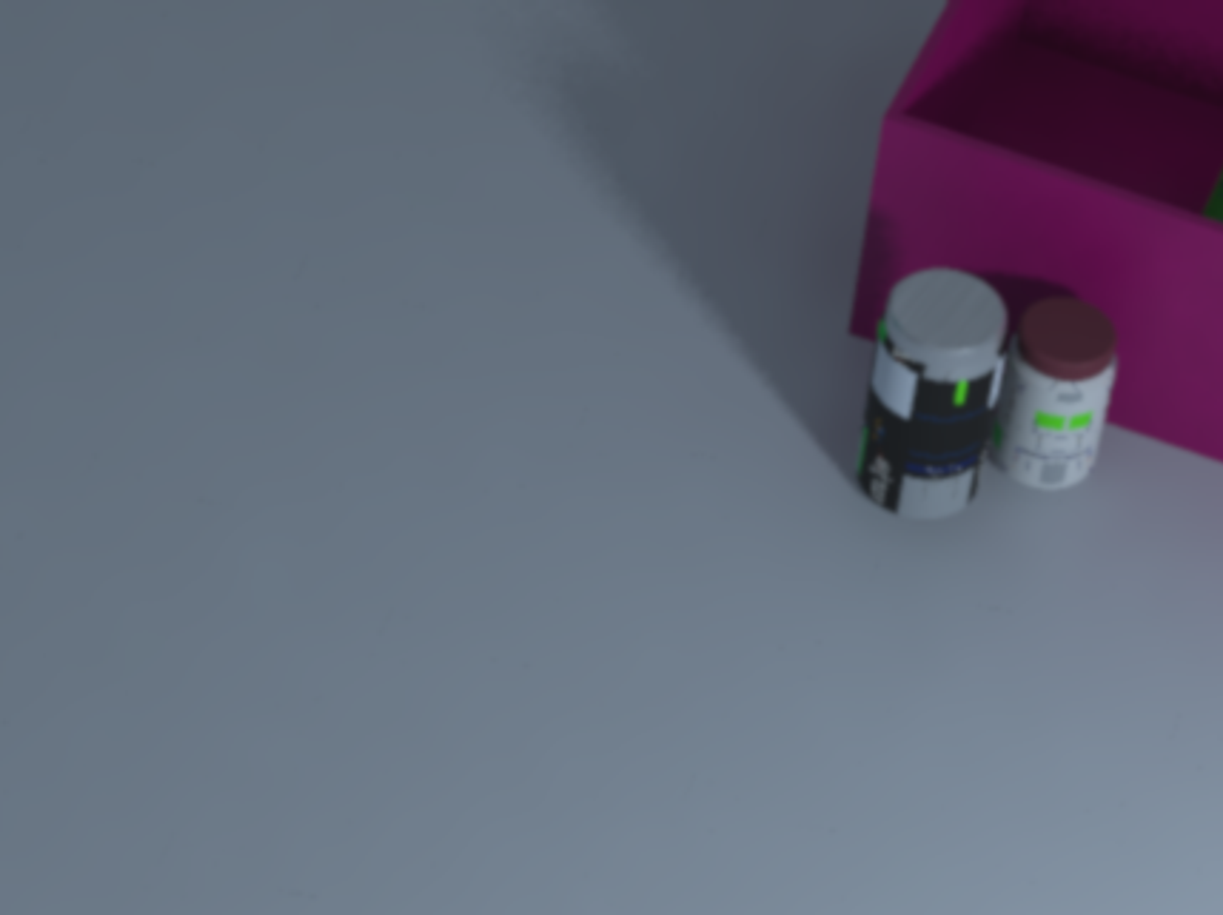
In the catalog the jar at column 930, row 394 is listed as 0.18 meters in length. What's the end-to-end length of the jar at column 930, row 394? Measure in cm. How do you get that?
Physical size ≈ 18.0 cm (as stated)
No estimate is needed, so the answer is 18.0 cm.
